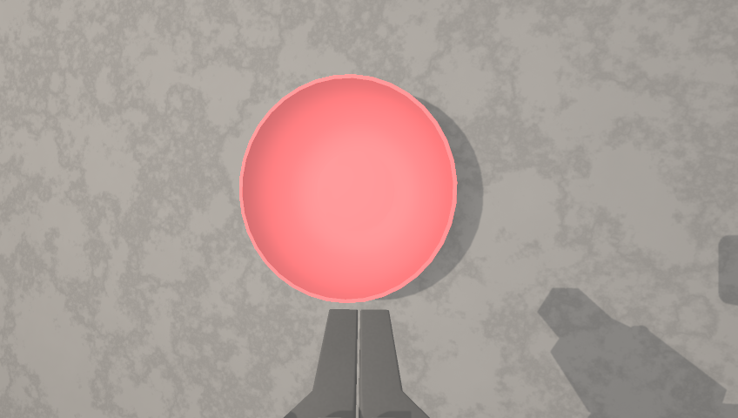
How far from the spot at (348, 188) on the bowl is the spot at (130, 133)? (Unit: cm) 25.9 centimeters
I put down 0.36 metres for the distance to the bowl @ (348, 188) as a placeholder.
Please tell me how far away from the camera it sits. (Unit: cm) 33 centimeters
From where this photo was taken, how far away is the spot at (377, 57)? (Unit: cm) 32.5 centimeters
